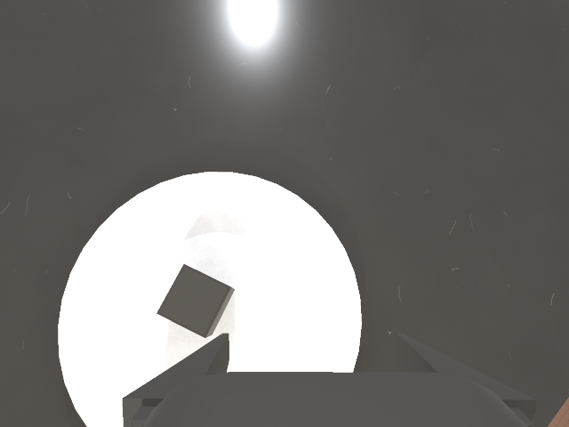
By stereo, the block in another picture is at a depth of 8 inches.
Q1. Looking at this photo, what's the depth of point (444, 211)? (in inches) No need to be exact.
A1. 10 inches

